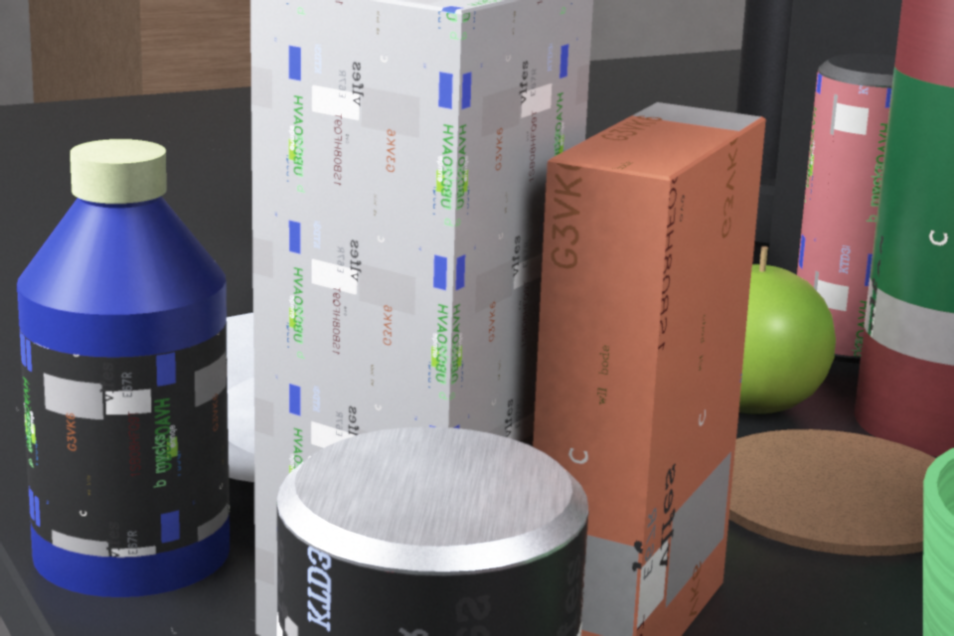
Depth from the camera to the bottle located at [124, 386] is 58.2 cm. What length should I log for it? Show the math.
Distance = 58.2 cm (your figure)
Edge pixels: (114, 139), (136, 596)
Size in pixels = √((136 − 114)² + (596 − 139)²) = 458 px
Focal length ≈ 1780 px
Real size = distance × size in pixels ÷ focal length = 58.2 × 458 ÷ 1780 = 15.0 cm
